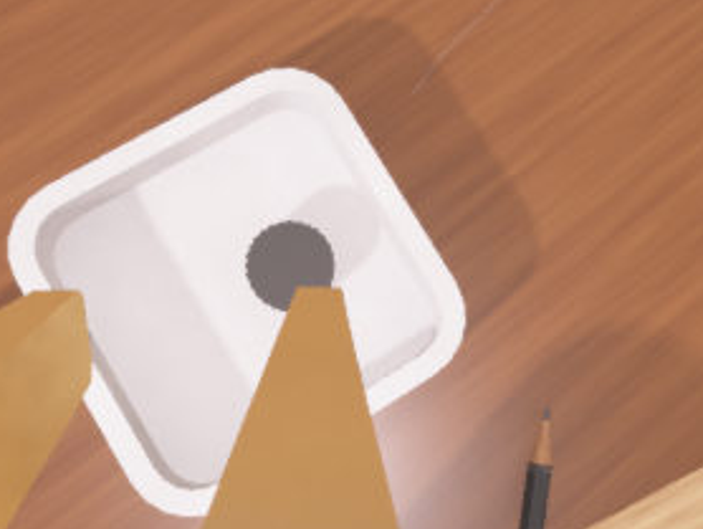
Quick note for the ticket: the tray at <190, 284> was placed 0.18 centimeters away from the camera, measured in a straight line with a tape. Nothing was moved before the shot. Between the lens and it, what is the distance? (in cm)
Roughly 32.1 centimeters. The 0.18 centimeters figure must have the wrong number or unit.
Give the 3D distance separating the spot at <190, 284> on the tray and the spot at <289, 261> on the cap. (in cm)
3.5 centimeters
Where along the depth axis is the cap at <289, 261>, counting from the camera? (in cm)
30.9 centimeters
